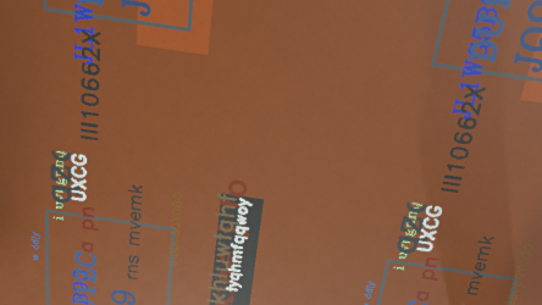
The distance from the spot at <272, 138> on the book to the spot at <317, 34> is 2 centimeters.
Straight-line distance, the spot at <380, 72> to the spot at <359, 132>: 1.1 centimeters.
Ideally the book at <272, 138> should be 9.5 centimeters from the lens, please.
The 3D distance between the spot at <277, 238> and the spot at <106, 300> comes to 3.8 centimeters.
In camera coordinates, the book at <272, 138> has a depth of 9.8 centimeters.
